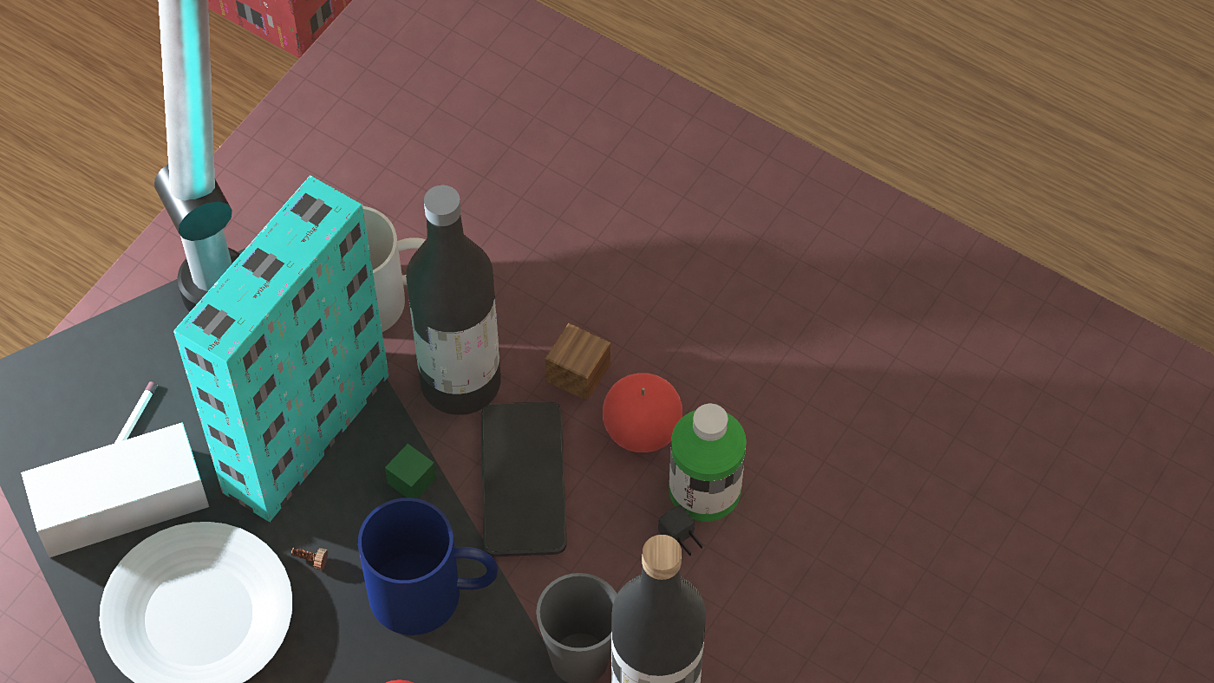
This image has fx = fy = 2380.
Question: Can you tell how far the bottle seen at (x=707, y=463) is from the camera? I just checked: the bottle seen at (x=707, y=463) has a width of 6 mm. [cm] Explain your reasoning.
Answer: 6 mm can't be right, so I'll go by the picture.
Real size ≈ 6.4 cm
Opposite edges: (670, 459), (743, 465)
Size in pixels = √((743 − 670)² + (465 − 459)²) = 73 px
Distance = focal length × real size ÷ size in pixels = 2380 × 6.4 ÷ 73 = 208.7 cm
